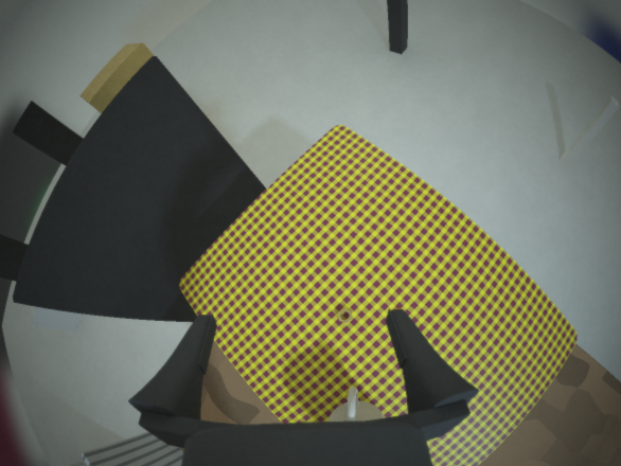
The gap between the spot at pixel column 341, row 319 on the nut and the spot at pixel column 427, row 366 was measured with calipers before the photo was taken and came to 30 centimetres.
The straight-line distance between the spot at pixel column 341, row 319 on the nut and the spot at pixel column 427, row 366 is 30 centimetres.
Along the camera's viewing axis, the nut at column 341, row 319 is 36.4 centimetres out.
